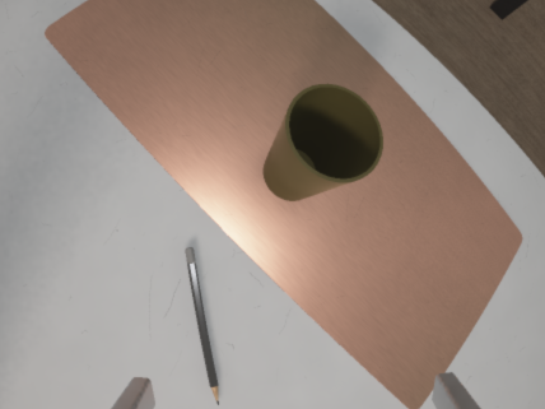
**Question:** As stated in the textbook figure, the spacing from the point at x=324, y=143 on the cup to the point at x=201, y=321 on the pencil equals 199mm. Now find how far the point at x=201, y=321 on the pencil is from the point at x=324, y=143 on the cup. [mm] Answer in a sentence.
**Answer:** The point at x=324, y=143 on the cup and the point at x=201, y=321 on the pencil are 199mm apart.

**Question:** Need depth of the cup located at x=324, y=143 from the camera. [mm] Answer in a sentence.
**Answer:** The camera is separated from the cup located at x=324, y=143 by 391mm.

